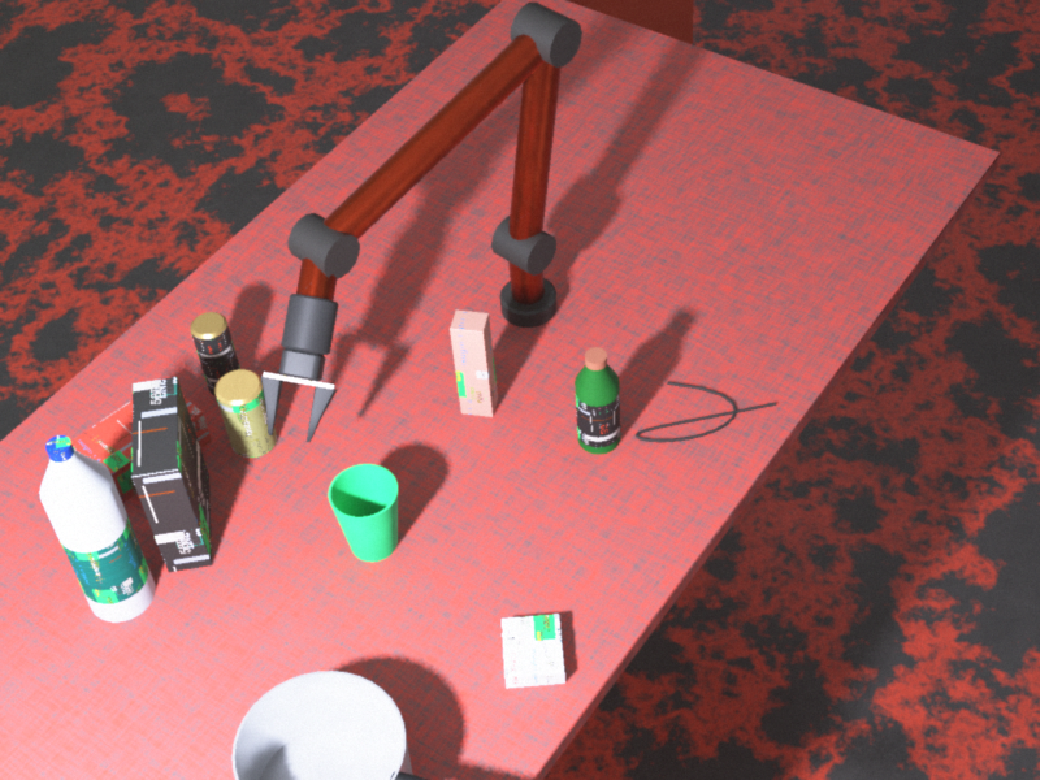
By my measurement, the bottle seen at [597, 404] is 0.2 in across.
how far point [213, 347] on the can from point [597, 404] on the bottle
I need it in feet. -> Close to 1.8 ft.
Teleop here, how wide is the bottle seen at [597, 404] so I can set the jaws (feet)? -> Roughly 0.2 ft. The 0.2 in figure must have the wrong number or unit.
